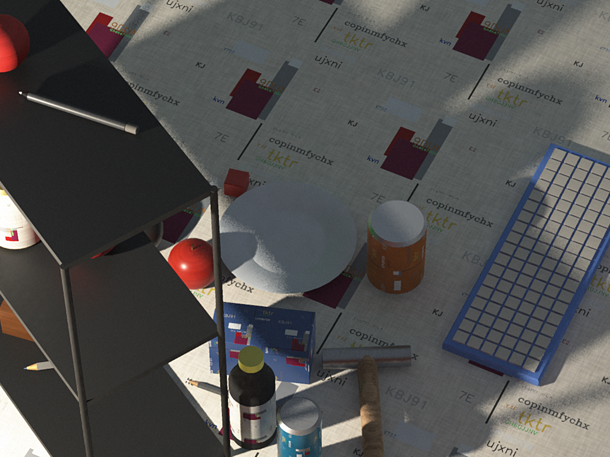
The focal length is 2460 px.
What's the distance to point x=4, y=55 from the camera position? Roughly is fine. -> About 2.6 meters.
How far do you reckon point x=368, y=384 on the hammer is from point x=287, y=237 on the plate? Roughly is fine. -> About 0.3 meters.
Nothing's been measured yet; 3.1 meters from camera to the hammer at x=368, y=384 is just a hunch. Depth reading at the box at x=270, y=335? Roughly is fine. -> About 3 meters.
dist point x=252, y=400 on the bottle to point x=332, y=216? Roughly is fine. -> About 0.4 meters.
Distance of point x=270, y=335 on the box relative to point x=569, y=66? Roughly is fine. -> About 0.6 meters.
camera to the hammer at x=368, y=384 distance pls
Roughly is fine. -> About 3 meters.
